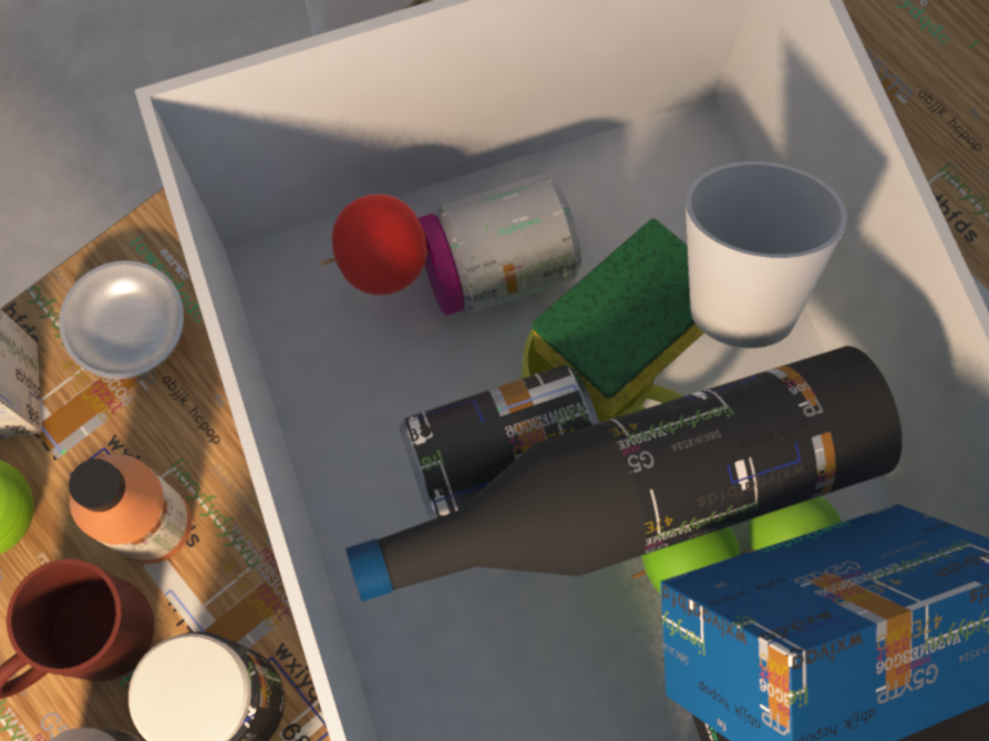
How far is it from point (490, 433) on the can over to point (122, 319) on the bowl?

33.3 centimetres

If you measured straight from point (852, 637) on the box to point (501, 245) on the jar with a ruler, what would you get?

37.7 centimetres

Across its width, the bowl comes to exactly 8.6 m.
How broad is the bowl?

That 8.6 m doesn't fit this picture. I'd estimate 8.6 centimetres.

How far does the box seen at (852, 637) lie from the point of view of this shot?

55.5 centimetres

